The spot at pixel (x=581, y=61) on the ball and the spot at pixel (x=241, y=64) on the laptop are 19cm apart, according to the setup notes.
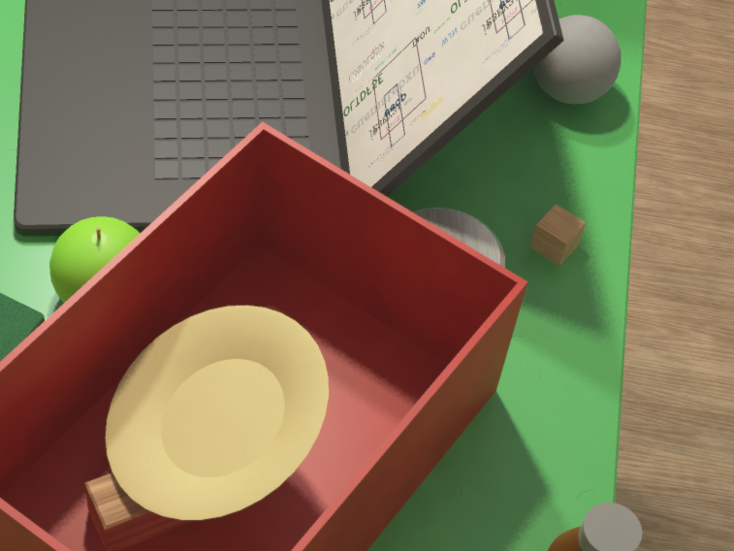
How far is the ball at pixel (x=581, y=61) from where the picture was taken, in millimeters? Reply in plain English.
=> Depth: 822 mm.
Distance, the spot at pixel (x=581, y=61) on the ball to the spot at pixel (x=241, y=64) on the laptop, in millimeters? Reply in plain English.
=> The stated value is 190 mm.
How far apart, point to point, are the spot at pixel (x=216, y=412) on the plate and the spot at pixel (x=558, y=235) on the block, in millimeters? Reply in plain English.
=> It comes to 216 mm.
